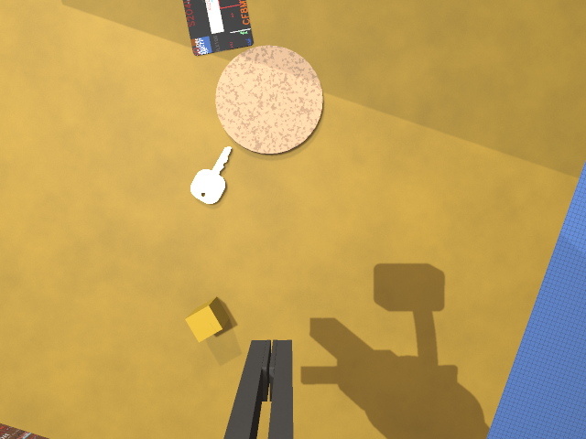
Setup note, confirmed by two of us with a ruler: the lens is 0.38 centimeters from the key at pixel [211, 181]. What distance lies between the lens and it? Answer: 0.38 centimeters can't be right. It looks like about 22.2 centimeters.
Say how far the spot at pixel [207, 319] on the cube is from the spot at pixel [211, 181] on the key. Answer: 11.6 centimeters
